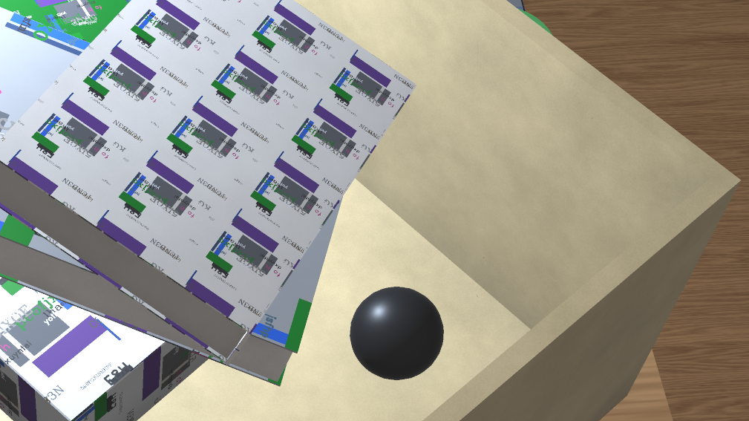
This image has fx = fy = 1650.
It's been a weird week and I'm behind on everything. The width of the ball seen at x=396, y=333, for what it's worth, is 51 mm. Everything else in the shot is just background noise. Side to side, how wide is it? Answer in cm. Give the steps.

Actual size ≈ 5.1 cm (from the question)
No estimate is needed, so the answer is 5.1 cm.
